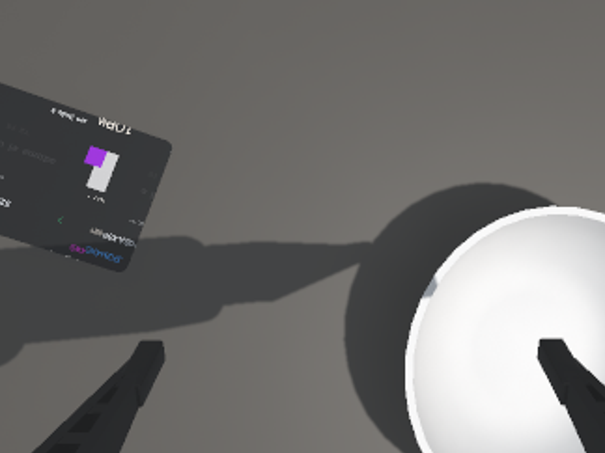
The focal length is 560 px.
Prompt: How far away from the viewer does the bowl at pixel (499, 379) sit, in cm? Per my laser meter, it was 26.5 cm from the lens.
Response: According to the information above, 26.5 cm.

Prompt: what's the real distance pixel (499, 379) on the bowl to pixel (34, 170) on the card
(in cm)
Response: I get 23 cm.

